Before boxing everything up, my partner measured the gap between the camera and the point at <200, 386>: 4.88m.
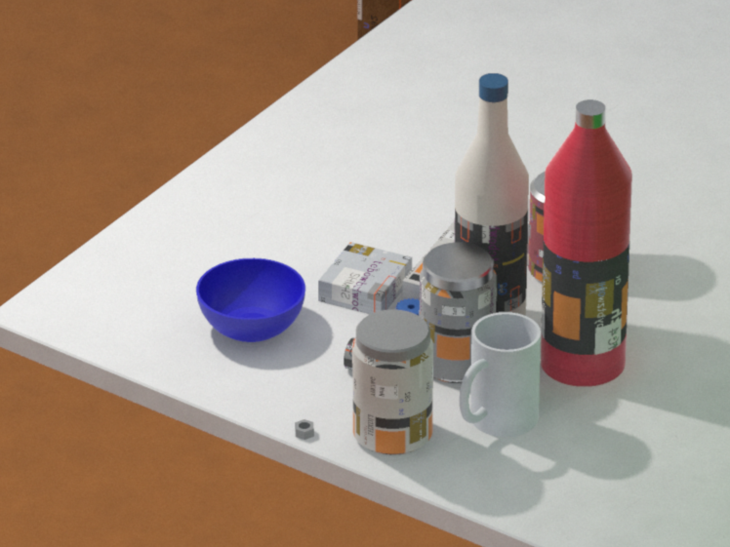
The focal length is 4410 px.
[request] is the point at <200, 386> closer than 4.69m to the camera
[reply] no
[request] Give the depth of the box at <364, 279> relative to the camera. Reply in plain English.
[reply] That's 5m.
